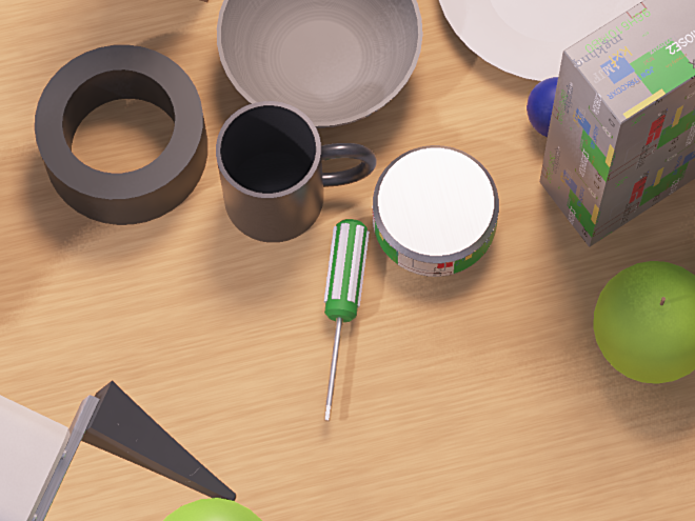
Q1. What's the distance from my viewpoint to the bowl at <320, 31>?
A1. About 1.55 meters.

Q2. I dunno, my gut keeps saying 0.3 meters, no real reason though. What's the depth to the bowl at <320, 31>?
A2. About 1.55 meters.

